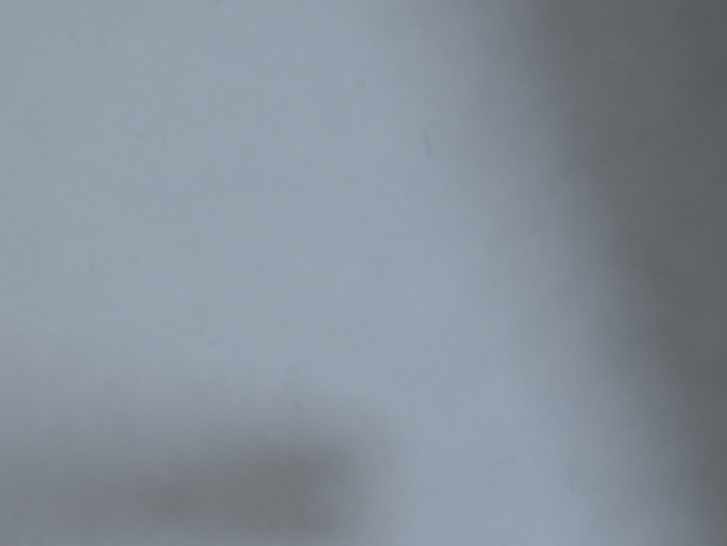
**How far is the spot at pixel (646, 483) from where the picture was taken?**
15 centimetres

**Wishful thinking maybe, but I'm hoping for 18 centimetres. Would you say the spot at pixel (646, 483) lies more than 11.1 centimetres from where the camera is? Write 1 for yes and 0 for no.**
1

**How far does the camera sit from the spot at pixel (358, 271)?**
13.7 centimetres

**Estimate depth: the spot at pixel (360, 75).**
12.9 centimetres

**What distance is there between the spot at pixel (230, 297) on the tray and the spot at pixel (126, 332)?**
1.3 centimetres

